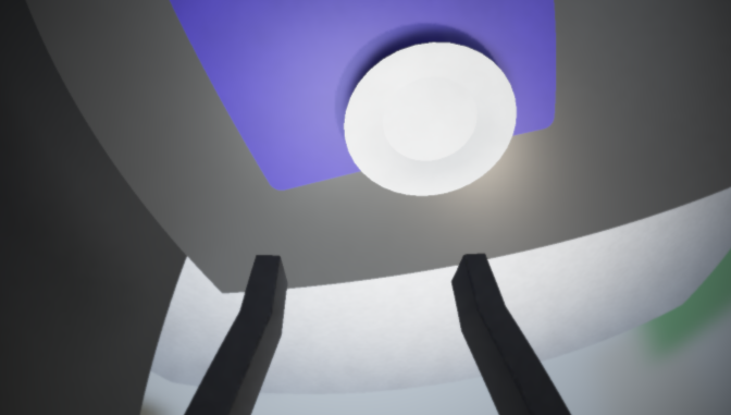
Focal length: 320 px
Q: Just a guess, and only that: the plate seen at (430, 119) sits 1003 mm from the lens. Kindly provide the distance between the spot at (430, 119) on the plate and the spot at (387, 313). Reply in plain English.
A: Around 2130 mm, point to point.
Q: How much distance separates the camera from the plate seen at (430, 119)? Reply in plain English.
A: Somewhere near 293 mm.
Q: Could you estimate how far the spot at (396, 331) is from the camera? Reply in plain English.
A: It's roughly 2499 mm from the lens.
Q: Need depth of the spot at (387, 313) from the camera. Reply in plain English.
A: 2247 mm or so.
